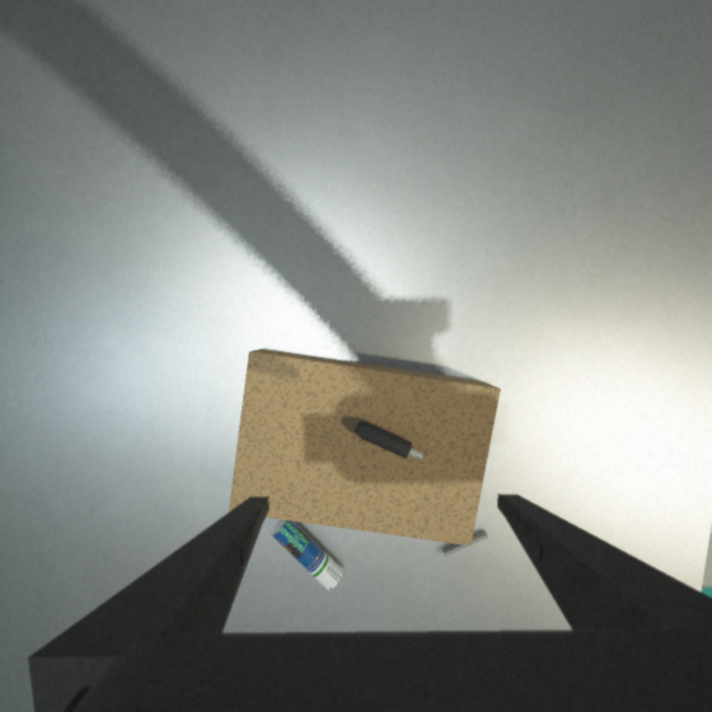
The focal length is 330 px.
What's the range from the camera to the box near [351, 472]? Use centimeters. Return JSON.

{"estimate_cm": 23.8}

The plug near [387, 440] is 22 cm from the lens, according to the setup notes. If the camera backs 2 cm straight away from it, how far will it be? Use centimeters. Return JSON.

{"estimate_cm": 24}

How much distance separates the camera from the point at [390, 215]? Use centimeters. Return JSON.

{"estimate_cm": 25}

